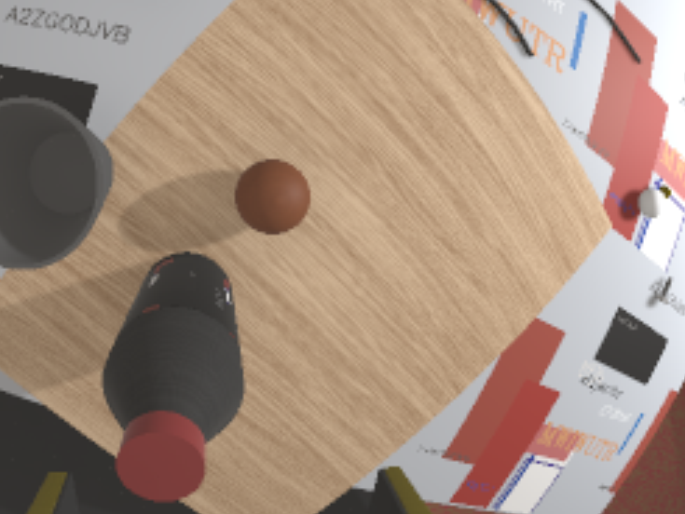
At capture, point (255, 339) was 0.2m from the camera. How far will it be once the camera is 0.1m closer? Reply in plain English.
That would be 0.1m.

